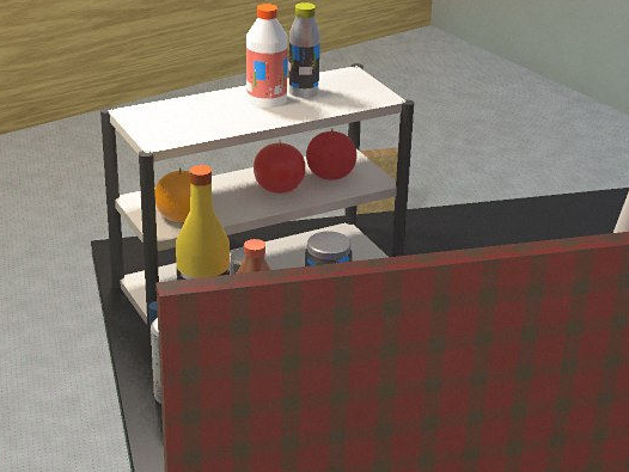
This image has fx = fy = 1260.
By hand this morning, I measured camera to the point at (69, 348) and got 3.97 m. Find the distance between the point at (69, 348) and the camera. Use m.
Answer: 3.97 m
